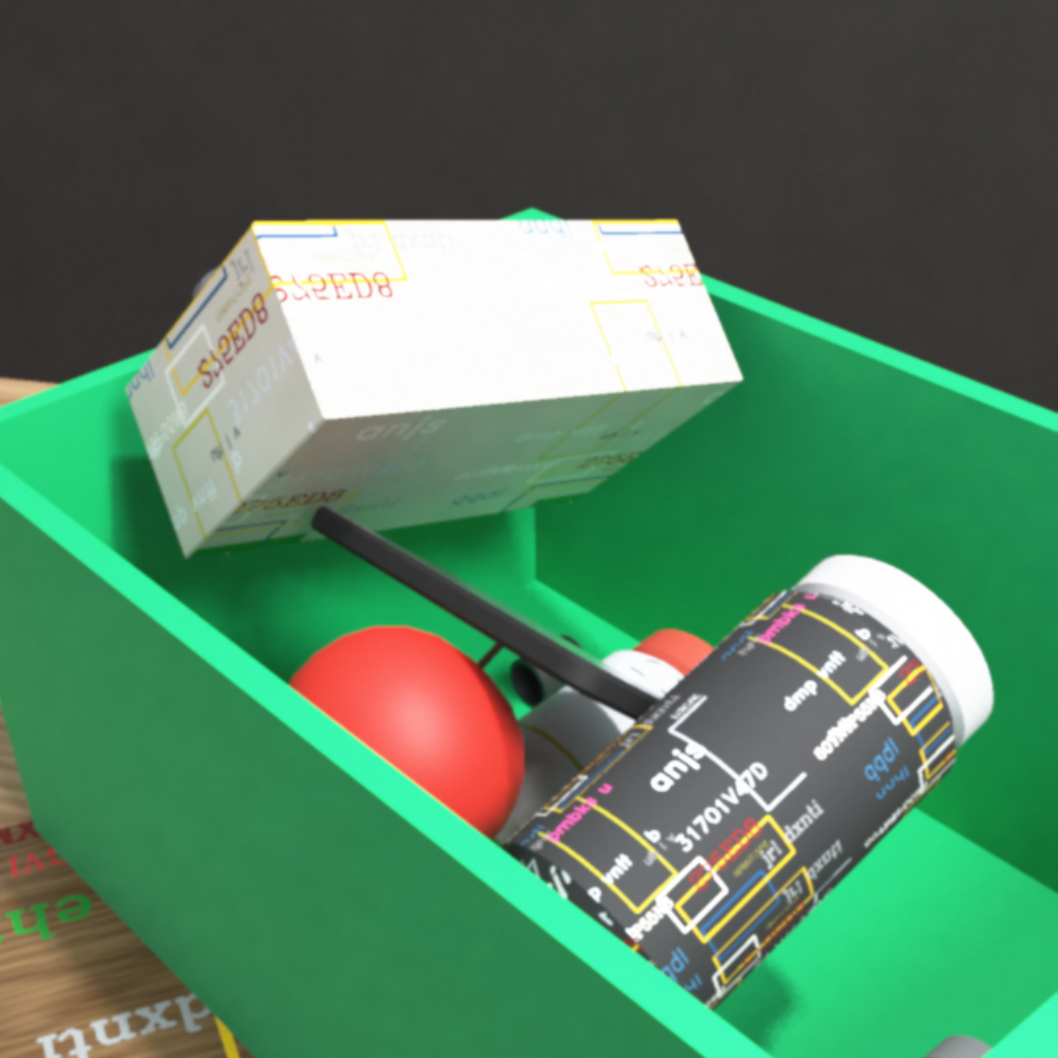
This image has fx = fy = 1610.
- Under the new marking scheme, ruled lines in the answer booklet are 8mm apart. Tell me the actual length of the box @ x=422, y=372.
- approximately 197mm
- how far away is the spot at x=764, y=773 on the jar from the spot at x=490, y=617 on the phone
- approximately 94mm
